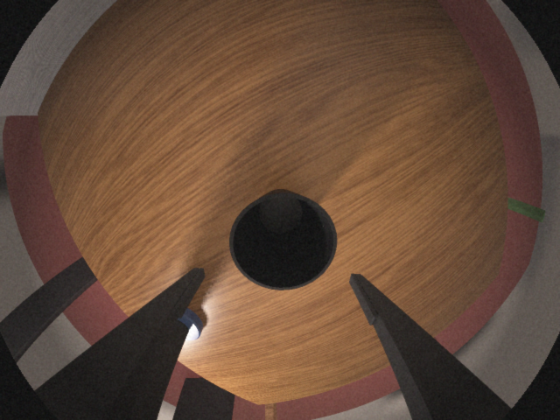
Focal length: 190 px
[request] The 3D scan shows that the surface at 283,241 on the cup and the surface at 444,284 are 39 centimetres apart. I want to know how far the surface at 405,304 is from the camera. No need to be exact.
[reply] Approximately 29 centimetres
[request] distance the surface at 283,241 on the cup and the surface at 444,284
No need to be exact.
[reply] 39 centimetres
